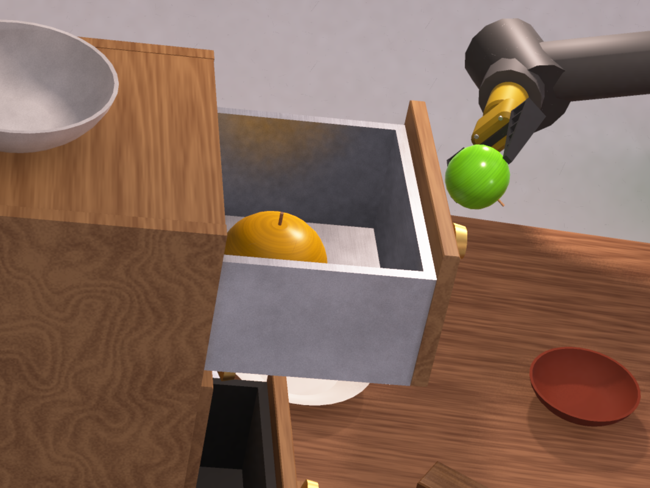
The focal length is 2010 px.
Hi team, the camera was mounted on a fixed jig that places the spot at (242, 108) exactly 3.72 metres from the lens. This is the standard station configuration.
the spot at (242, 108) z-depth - 3.72 metres
